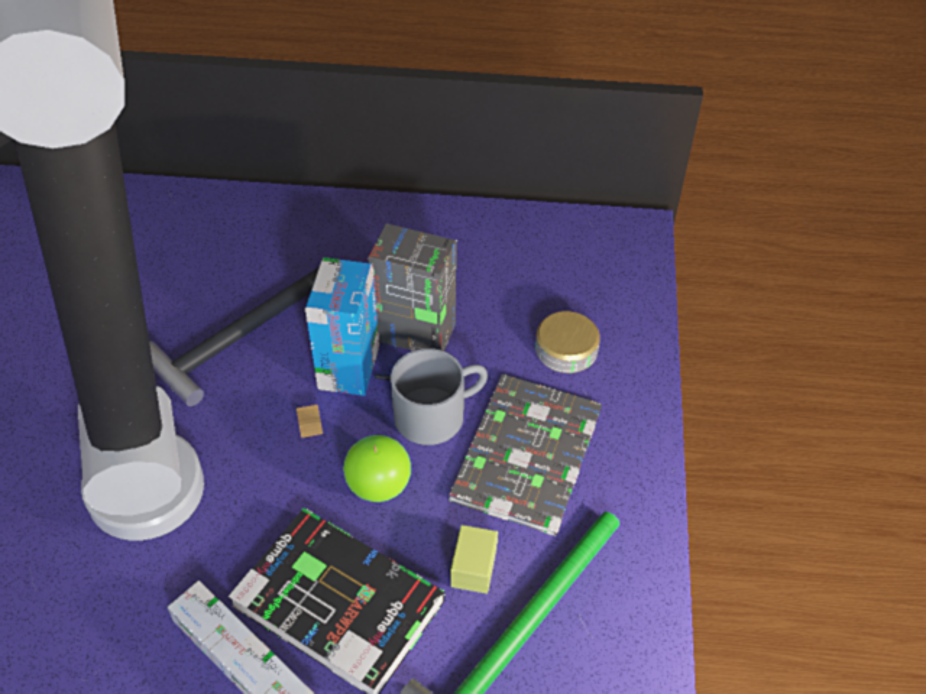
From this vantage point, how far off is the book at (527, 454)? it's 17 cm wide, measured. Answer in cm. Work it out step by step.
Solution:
Real size ≈ 17.0 cm (from the question)
Edge pixels: (477, 435), (578, 471)
Apparent size = √((578 − 477)² + (471 − 435)²) = 107 px
Focal length ≈ 1100 px
Distance from the camera = focal length × real size ÷ apparent size = 1100 × 17.0 ÷ 107 = 174.8 cm
